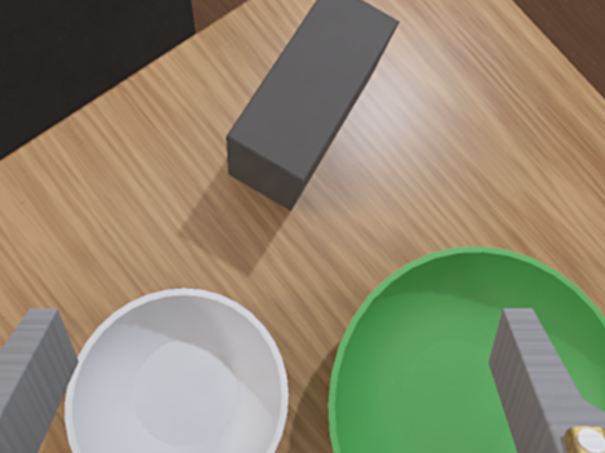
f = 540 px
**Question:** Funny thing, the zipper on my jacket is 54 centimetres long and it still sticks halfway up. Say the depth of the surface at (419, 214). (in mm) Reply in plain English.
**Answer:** The depth of the surface at (419, 214) is 324 mm.

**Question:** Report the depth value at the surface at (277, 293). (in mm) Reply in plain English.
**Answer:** Measured from the camera, the surface at (277, 293) is 304 mm away.

